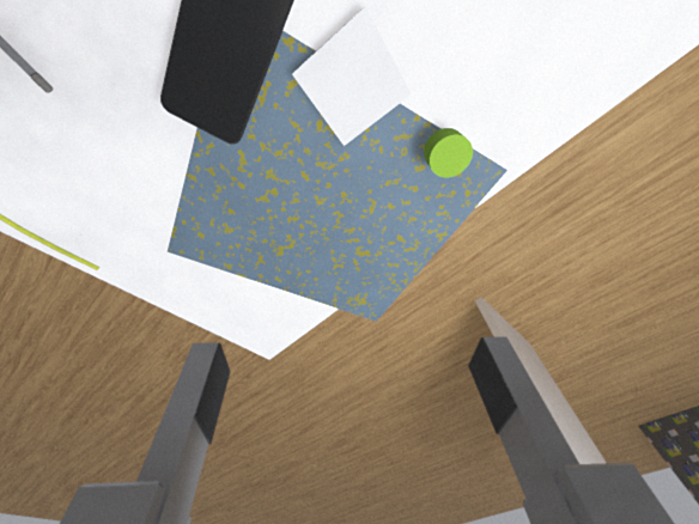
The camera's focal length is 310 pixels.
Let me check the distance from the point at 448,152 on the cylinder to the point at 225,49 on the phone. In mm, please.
~205 mm
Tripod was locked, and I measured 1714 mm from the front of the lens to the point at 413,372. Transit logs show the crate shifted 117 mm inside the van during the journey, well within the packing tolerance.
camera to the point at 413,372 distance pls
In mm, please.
1714 mm.
